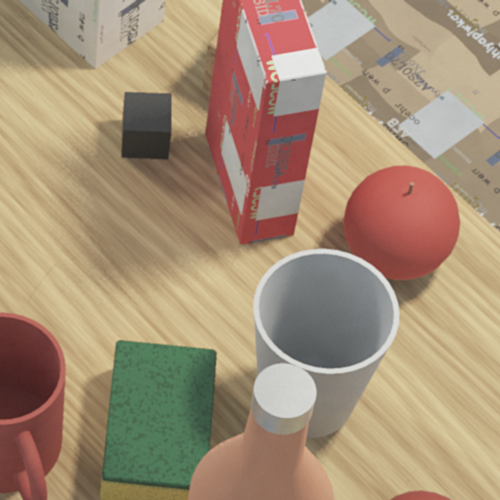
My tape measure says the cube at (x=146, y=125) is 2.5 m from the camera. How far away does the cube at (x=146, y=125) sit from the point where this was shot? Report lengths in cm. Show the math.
Depth ≈ 250.0 cm (given)
No estimate is needed, so the answer is 250.0 cm.
